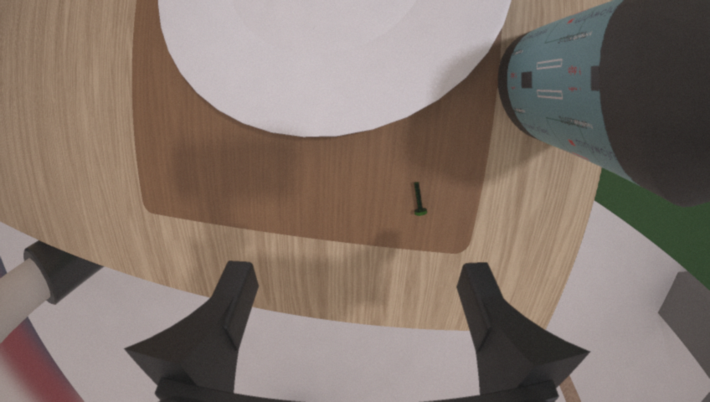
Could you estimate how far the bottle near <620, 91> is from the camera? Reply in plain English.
The distance from the camera to the bottle near <620, 91> is 50 millimetres.

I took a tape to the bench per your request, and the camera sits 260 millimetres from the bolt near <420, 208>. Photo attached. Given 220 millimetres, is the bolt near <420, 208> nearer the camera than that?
no

